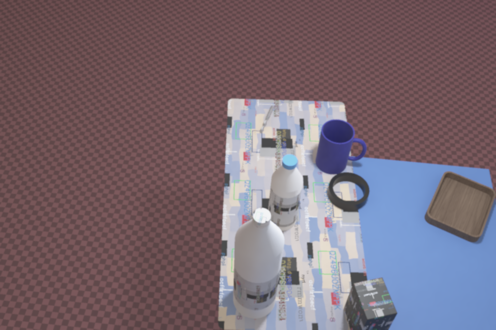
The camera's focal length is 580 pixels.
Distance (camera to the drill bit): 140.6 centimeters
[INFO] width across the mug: 10.6 centimeters
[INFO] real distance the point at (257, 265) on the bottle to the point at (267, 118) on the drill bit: 54.7 centimeters
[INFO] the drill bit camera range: 140.6 centimeters
